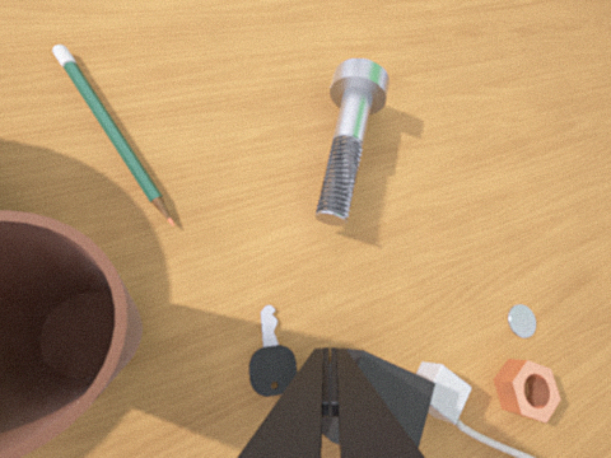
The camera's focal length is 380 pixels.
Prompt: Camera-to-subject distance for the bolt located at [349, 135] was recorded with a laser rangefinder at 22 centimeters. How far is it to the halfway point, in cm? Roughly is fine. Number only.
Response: 11

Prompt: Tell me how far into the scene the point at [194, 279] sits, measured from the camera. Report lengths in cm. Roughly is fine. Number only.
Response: 20

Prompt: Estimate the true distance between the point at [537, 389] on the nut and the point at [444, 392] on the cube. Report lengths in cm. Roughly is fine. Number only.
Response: 8

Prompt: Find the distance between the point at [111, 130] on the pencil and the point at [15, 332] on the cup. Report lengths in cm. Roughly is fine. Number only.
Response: 11

